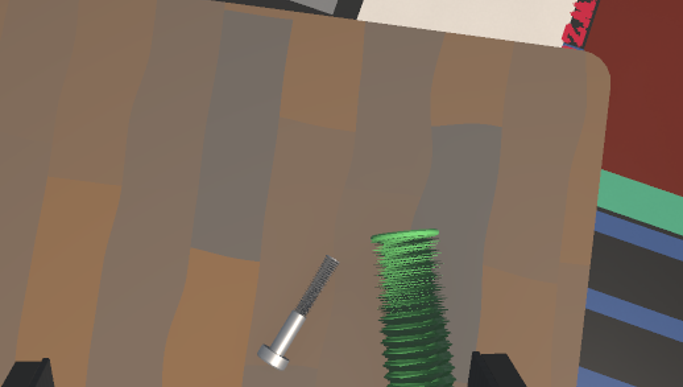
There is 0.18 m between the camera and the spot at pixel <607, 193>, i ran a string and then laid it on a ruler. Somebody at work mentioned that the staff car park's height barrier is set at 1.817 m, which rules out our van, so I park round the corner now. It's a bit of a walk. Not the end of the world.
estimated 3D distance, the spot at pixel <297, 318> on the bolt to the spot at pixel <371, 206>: 0.035 m
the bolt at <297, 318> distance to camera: 0.159 m
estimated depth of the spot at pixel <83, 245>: 0.162 m
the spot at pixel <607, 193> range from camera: 0.18 m
